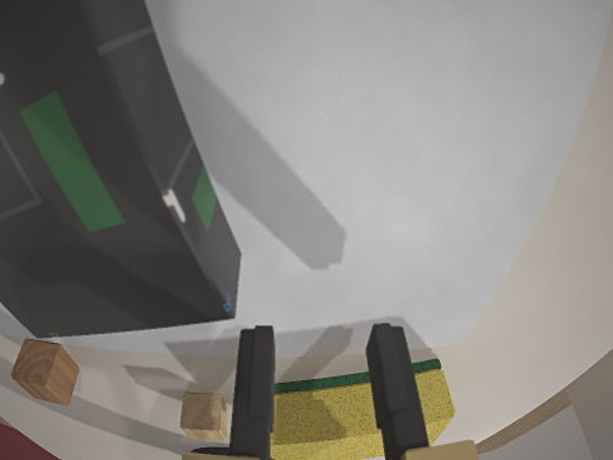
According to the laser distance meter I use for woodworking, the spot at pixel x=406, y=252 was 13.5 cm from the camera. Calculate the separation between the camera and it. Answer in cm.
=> 13.5 cm
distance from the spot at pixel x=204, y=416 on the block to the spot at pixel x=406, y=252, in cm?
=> 17.2 cm
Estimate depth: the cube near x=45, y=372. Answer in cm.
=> 15.3 cm
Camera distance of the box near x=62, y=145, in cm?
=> 6.2 cm
